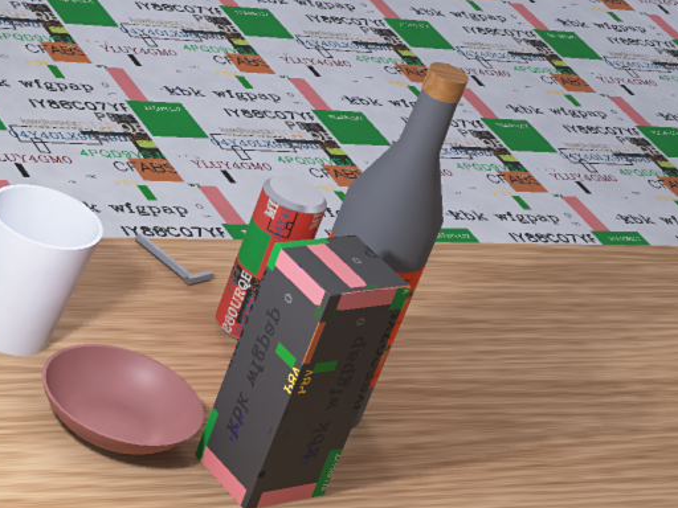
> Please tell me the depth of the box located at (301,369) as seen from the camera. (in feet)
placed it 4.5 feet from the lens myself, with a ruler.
It's 4.5 feet, as stated.
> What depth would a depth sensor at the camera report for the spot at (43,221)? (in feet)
That's 4.9 feet.
